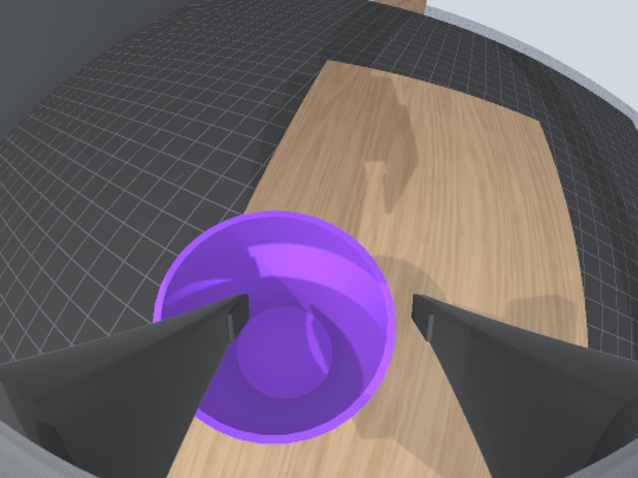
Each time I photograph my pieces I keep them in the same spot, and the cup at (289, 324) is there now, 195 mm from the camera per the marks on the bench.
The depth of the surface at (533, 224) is 249 mm.
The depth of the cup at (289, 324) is 195 mm.
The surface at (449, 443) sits 159 mm from the camera.
